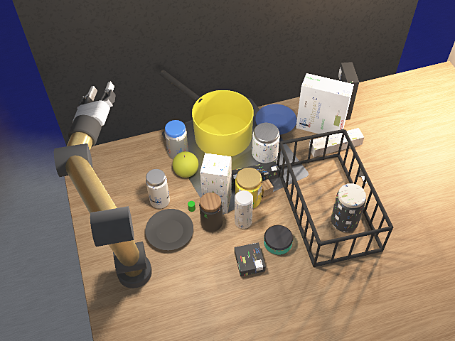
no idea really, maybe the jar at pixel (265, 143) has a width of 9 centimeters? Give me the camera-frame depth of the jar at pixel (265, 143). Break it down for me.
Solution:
Physical size ≈ 8.1 cm
Opposite edges: (252, 143), (278, 143)
Size in the image = 278 - 252 = 26 px
Focal length ≈ 570 px
Depth = focal length × physical size / size in the image = 570 × 8.1 / 26 = 177.6 cm
